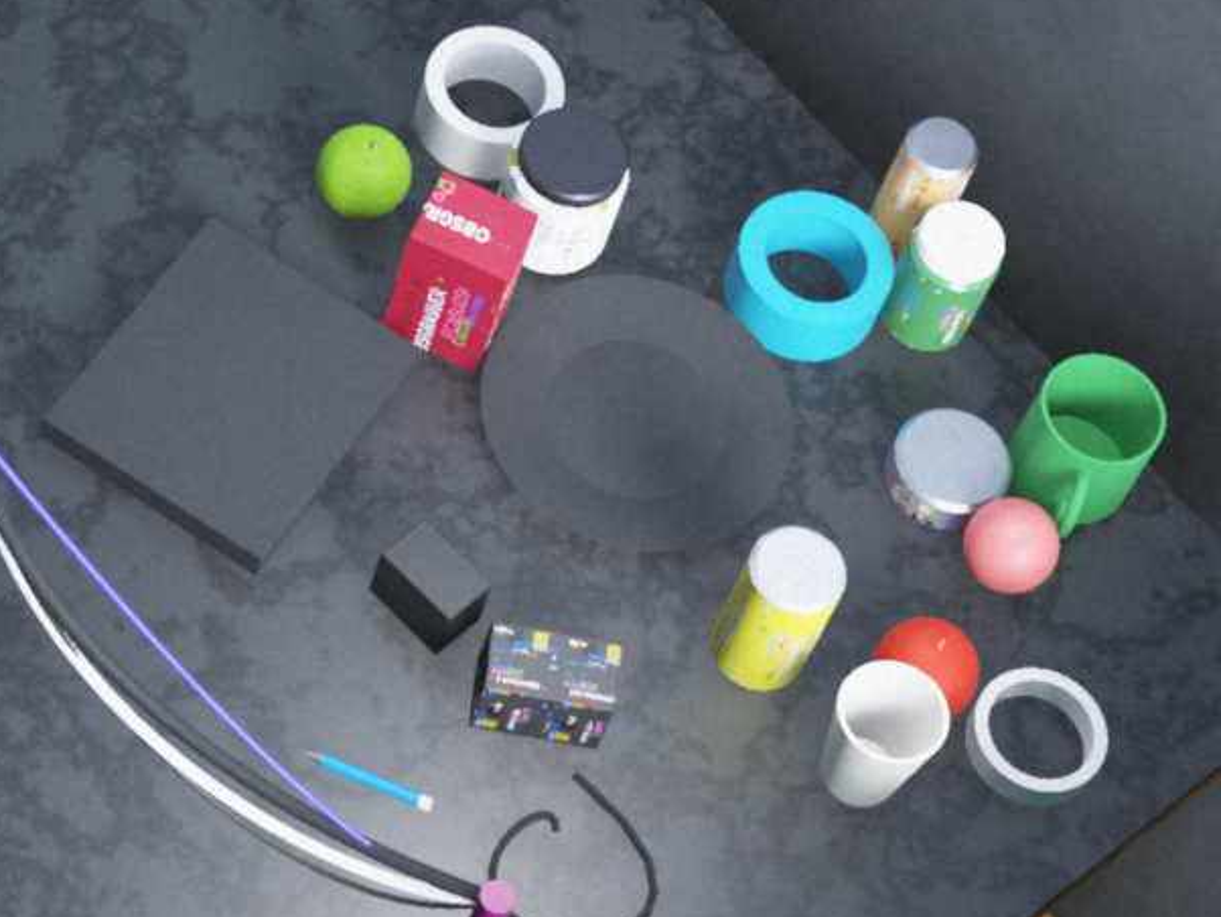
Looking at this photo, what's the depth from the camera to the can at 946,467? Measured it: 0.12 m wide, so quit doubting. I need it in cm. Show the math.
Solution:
Real size ≈ 12.0 cm (given)
Opposite edges: (904, 510), (988, 426)
Apparent size = √((988 − 904)² + (510 − 426)²) = 119 px
Focal length ≈ 4340 px
Depth = focal length × real size / apparent size = 4340 × 12.0 / 119 = 437.6 cm
